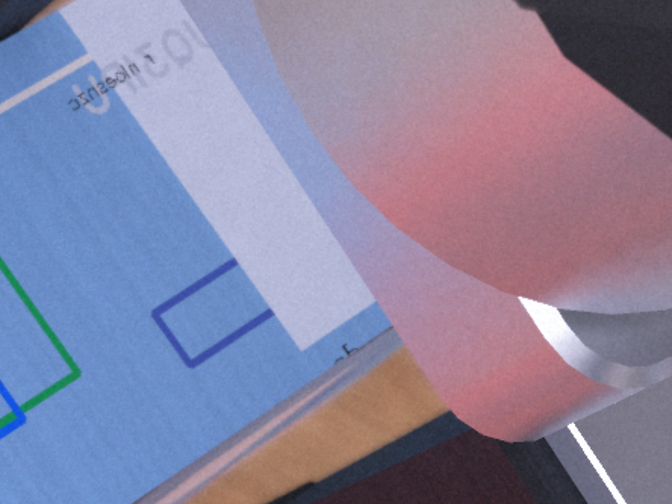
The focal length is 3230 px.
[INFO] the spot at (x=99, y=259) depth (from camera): 421 mm.
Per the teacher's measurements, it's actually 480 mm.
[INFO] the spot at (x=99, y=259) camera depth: 480 mm.
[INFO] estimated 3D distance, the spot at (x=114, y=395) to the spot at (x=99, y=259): 21 mm.
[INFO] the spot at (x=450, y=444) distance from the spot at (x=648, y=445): 26 mm.
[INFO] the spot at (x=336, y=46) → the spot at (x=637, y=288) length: 45 mm.
